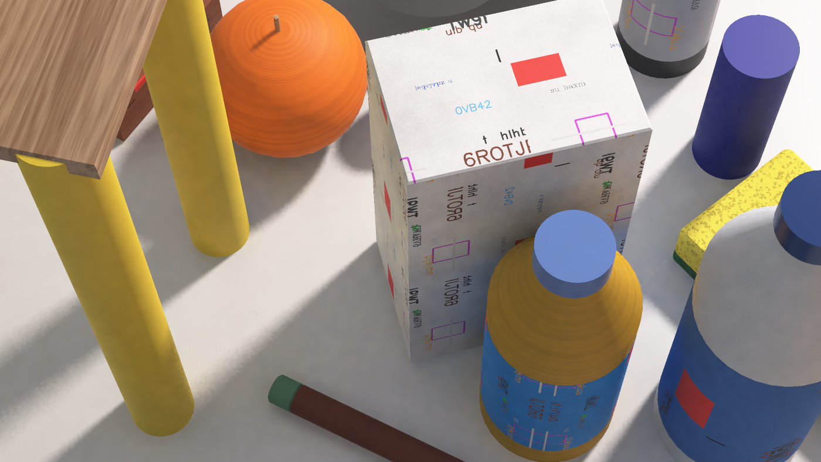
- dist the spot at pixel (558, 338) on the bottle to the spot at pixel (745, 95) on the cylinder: 17 cm.
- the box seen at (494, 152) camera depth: 57.1 cm.
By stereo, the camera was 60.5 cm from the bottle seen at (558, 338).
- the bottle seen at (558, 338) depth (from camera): 60.5 cm.
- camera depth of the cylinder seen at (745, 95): 70.9 cm.
